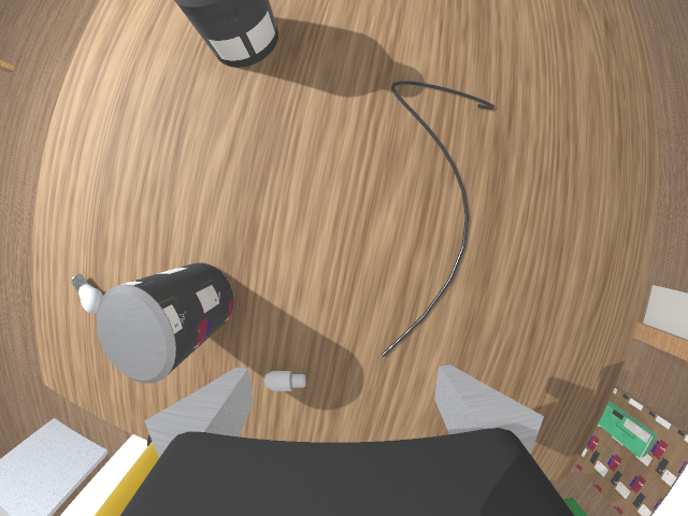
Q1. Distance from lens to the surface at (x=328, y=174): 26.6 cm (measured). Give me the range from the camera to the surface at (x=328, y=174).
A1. 26.6 cm

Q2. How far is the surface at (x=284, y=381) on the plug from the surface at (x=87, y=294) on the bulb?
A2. approximately 23.2 cm

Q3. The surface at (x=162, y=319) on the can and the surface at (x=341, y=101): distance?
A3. approximately 23.1 cm

